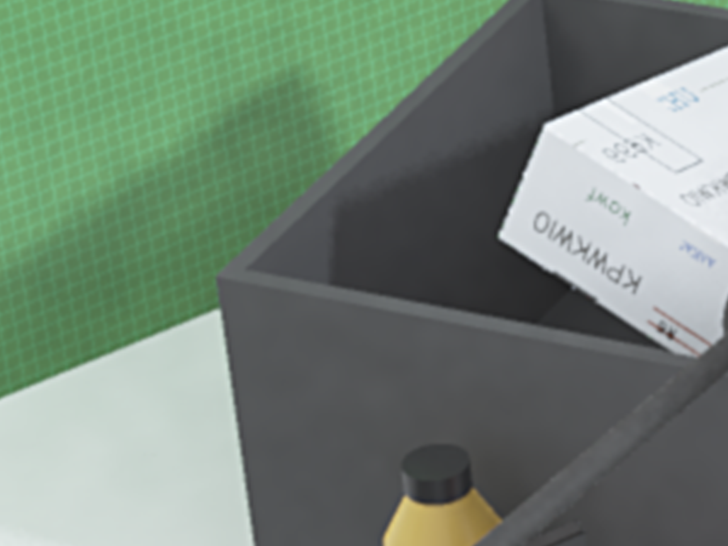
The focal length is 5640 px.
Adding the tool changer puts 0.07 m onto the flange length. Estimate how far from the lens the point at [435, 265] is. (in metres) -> Looks like 2.67 m.
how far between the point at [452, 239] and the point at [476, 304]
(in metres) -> About 0.05 m apart.
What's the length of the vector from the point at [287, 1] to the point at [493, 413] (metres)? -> Just about 0.44 m.
